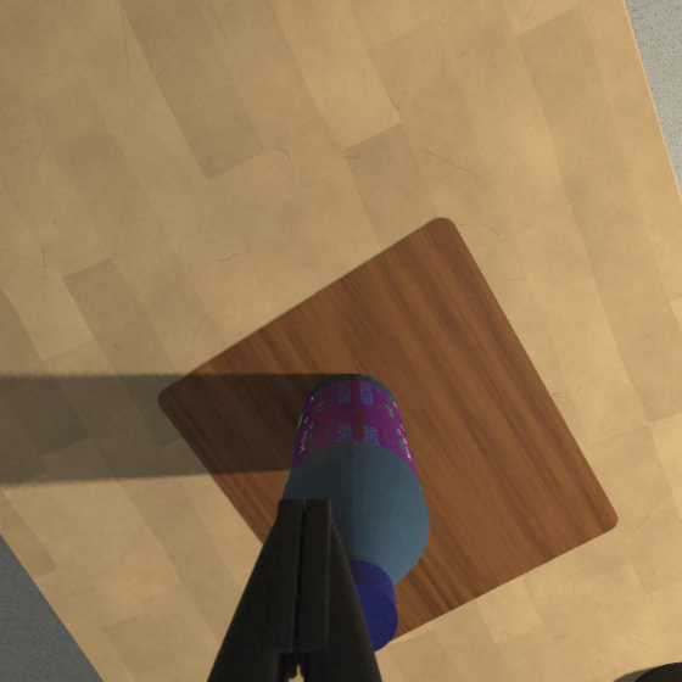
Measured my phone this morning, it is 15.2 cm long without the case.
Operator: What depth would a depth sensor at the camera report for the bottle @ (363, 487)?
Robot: About 21.3 cm
